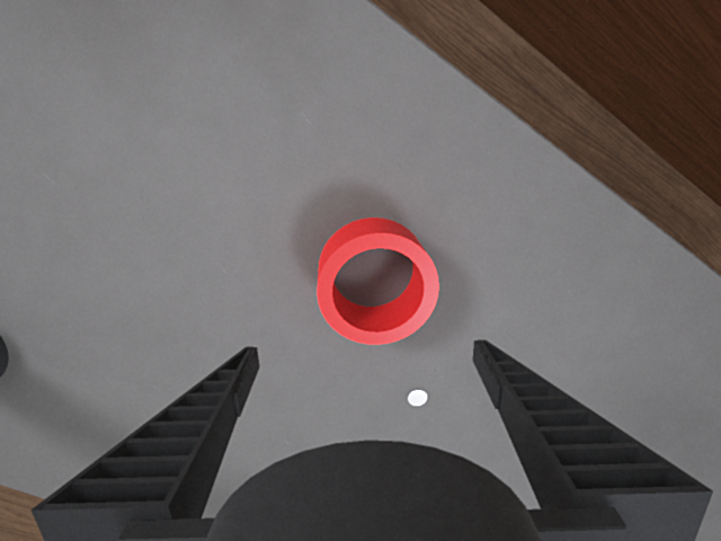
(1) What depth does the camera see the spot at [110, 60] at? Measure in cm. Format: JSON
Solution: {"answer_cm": 29.8}
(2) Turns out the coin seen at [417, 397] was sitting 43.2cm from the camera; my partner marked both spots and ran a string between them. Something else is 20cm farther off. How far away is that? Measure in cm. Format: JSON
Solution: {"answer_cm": 63.2}
